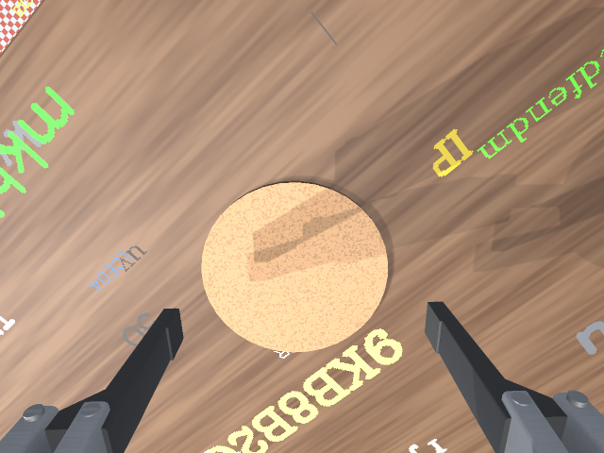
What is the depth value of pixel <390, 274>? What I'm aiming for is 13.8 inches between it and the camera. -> I'd say 7.4 inches.
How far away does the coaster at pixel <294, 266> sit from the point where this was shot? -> I'd say 7.2 inches.
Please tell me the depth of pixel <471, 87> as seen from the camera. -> I'd estimate 6.3 inches.
